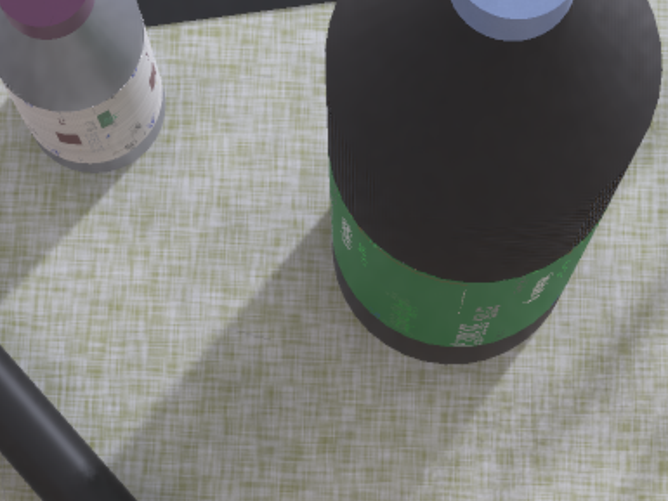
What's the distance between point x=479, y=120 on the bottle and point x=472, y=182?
2.3 centimetres
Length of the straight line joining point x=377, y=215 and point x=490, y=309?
9.1 centimetres
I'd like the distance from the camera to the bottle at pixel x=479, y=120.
50.4 centimetres
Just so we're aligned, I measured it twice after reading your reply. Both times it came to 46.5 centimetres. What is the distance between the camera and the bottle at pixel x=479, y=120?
46.5 centimetres
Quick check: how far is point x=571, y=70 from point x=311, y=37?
27.5 centimetres
